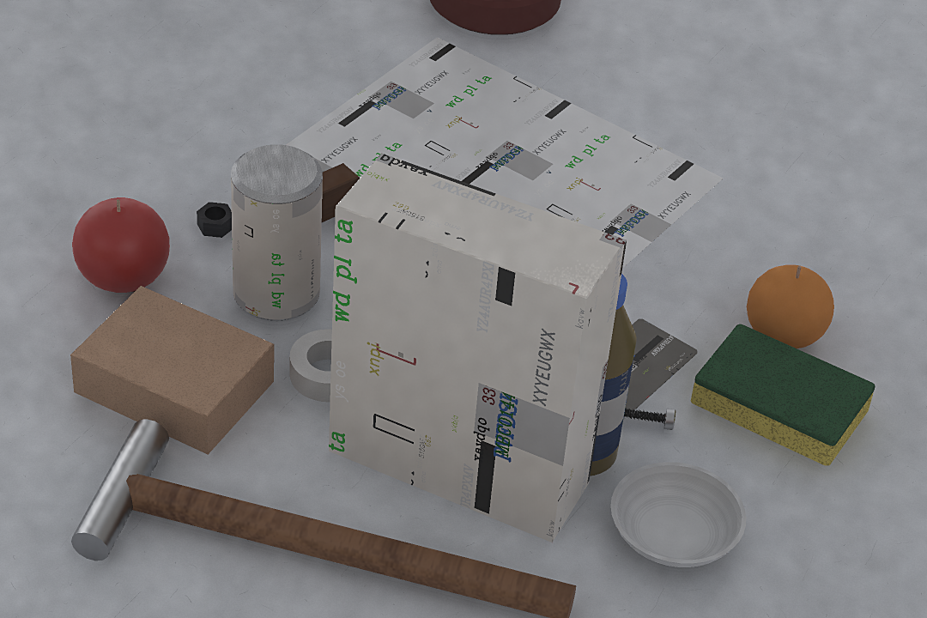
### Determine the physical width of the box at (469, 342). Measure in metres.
0.19 m

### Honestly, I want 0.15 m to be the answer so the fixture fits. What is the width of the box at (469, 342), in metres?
0.19 m

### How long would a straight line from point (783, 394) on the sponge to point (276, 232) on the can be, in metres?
0.38 m

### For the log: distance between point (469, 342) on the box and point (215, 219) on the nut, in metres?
0.38 m

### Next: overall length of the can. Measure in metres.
0.13 m

